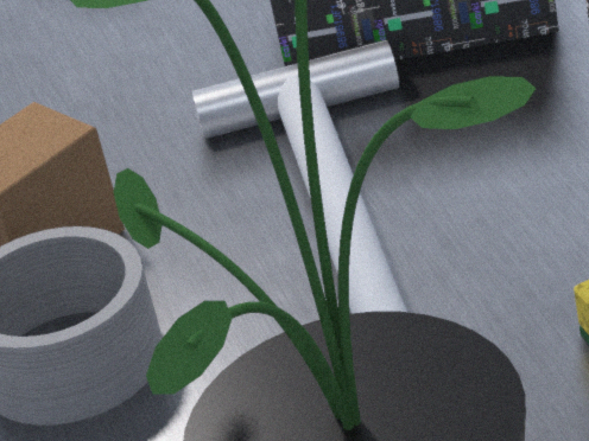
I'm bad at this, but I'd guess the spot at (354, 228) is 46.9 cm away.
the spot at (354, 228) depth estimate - 114.1 cm
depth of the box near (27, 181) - 115.9 cm
